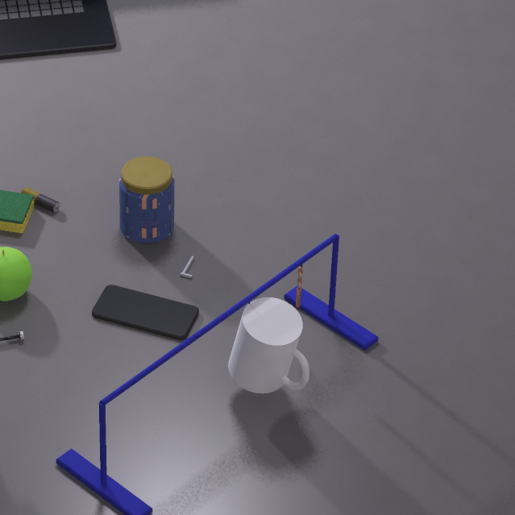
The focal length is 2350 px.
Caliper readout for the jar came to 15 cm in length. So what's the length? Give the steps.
True size = 15.0 cm, as given
So the length is 15.0 cm.
